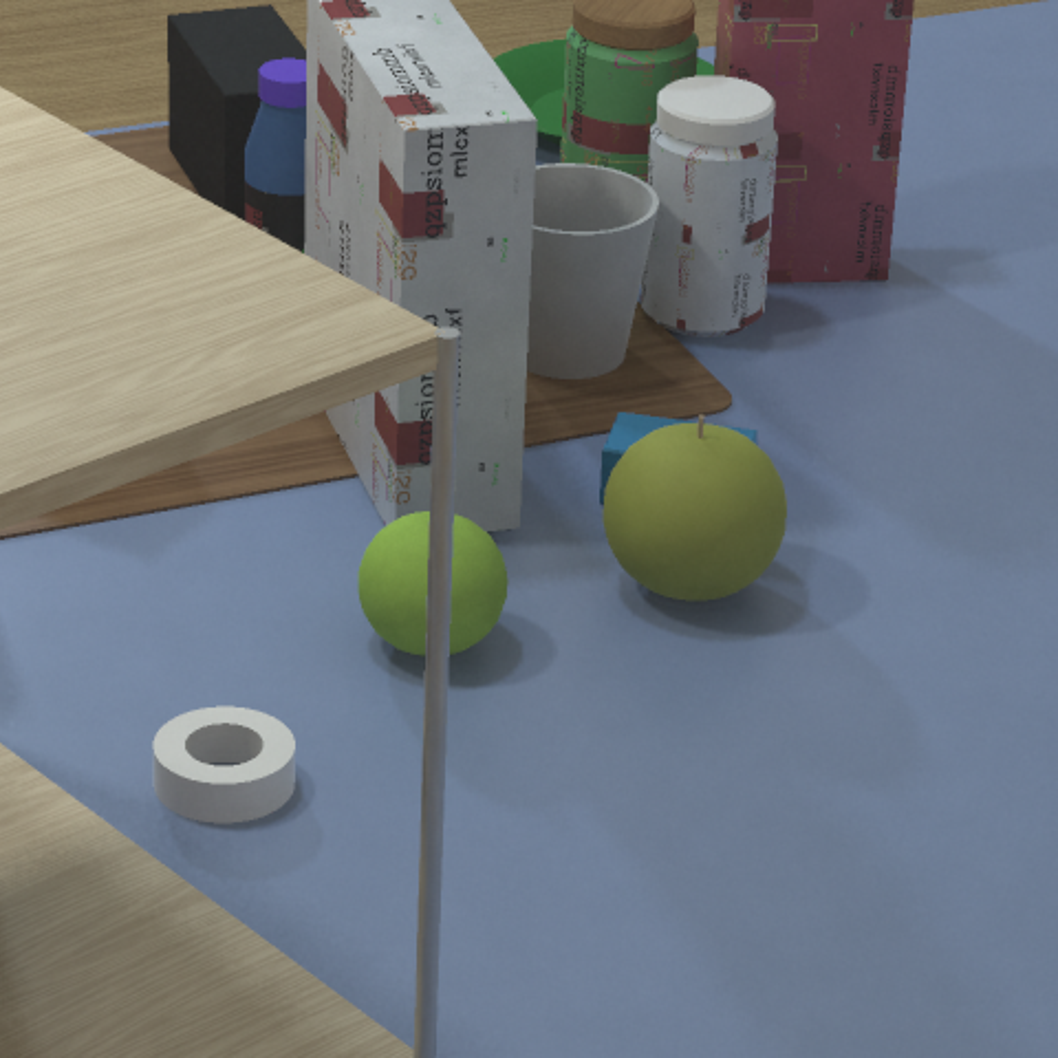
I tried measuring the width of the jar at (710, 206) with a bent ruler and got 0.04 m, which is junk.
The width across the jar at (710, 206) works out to 0.06 m.
